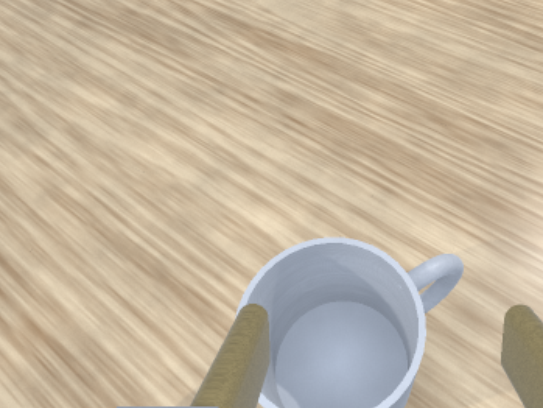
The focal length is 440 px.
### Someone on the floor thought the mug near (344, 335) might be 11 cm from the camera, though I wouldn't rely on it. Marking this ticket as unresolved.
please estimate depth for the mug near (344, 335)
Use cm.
Looks like 26 cm.

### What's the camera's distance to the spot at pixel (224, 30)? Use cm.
44 cm or so.

